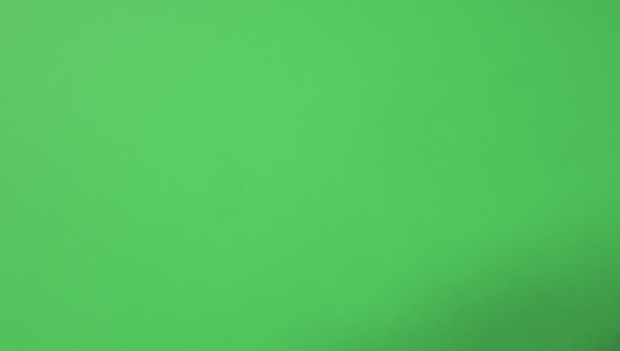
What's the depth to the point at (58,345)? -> About 4.5 inches.
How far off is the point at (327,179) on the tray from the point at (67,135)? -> Straight line: 1.8 inches.
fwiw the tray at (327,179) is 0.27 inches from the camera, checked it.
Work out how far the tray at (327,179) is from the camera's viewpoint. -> 0.27 inches can't be right. It looks like about 3.6 inches.
